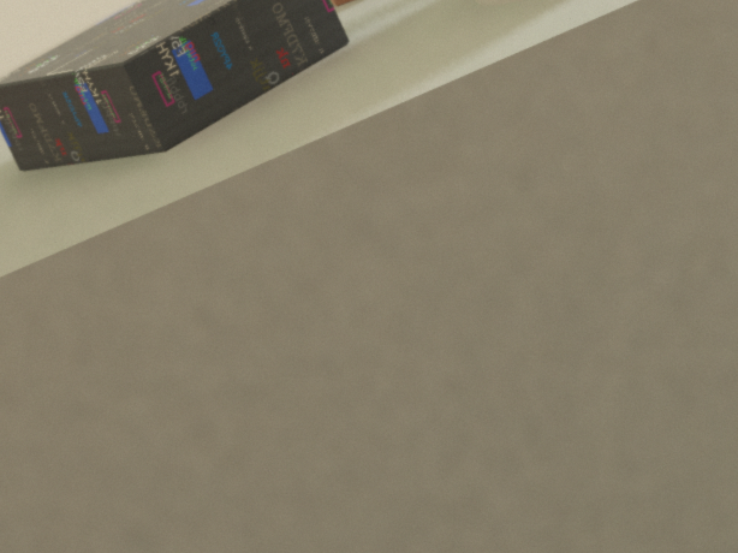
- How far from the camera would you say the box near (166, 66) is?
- 1052 mm
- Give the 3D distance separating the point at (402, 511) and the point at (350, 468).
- 18 mm
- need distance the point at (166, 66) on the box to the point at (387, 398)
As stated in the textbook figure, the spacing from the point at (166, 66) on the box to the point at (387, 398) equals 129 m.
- That 129 m doesn't fit this picture. I'd estimate 129 mm.
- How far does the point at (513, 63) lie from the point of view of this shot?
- 962 mm
